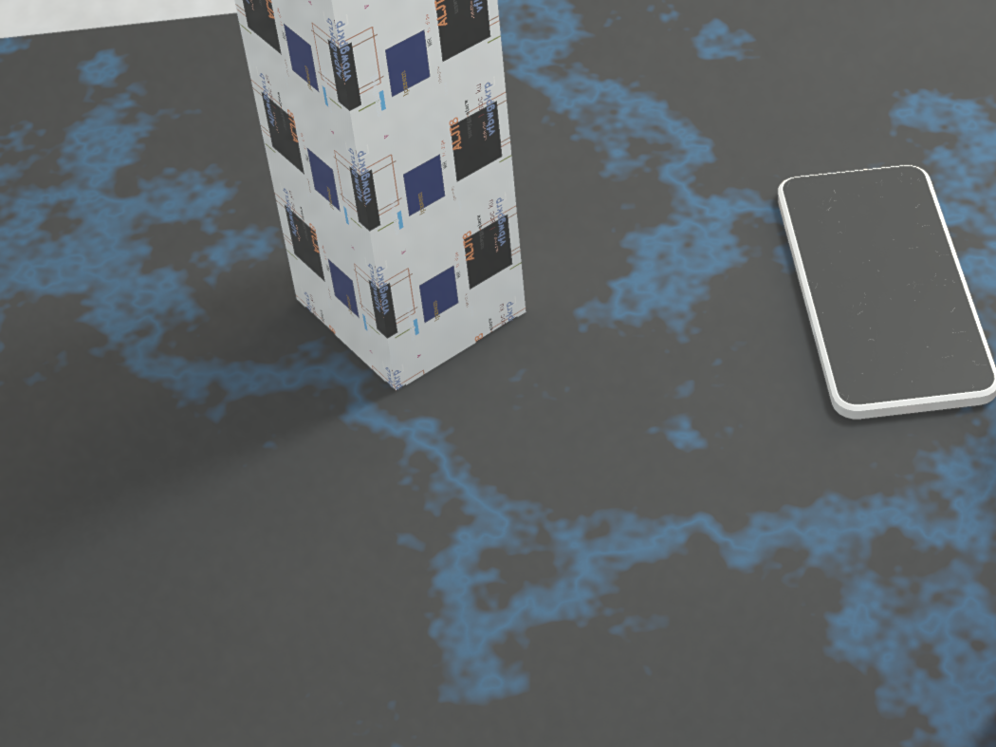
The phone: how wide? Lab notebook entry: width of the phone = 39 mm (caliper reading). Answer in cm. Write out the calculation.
Physical span = 3.9 cm, as given
There's nothing to calculate: the width is 3.9 cm.
